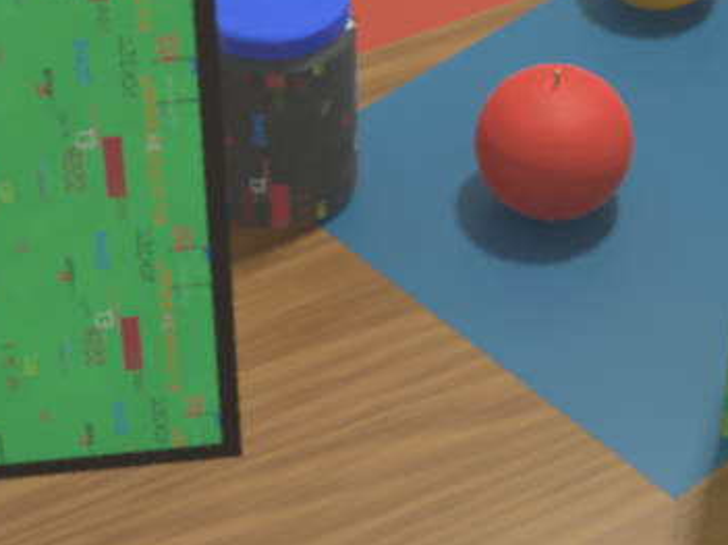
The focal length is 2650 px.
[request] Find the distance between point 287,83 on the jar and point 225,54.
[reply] It comes to 3.4 centimeters.
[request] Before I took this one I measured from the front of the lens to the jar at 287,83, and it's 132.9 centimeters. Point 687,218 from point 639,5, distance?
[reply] I get 16.5 centimeters.
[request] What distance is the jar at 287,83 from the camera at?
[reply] Depth: 132.9 centimeters.
